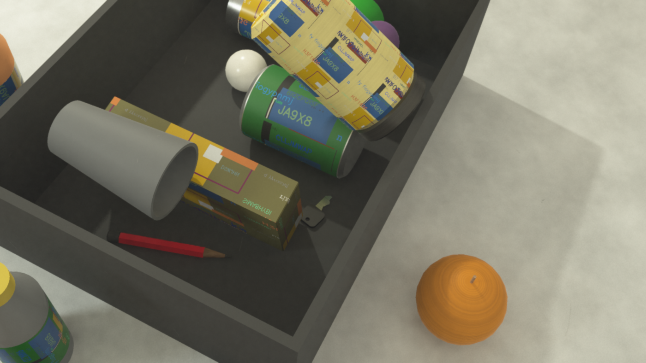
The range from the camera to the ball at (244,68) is 0.695 meters.
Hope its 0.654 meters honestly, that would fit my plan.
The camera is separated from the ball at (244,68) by 0.695 meters.
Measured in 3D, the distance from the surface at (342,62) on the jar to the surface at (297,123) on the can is 0.101 meters.
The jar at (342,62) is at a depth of 0.546 meters.
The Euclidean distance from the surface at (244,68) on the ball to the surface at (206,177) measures 0.164 meters.
